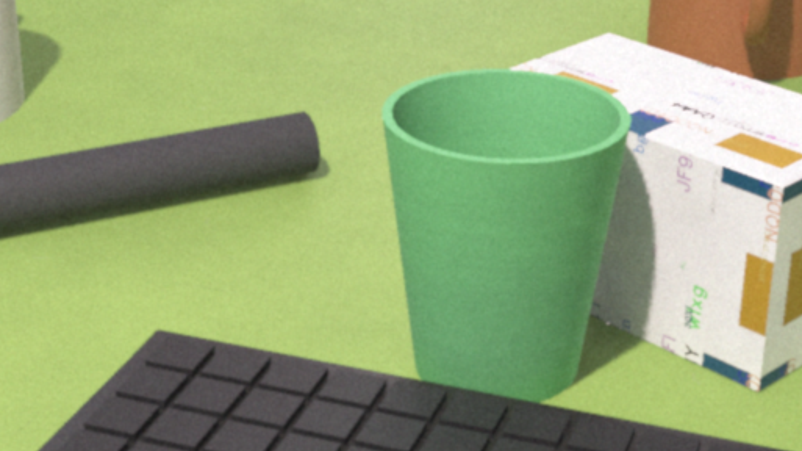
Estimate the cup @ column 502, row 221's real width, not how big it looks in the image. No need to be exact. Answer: 6 cm
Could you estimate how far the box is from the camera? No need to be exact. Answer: 53 cm
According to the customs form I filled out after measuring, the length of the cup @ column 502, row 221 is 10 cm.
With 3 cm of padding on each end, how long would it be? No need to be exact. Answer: 16 cm
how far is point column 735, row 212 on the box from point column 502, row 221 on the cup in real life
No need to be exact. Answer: 8 cm
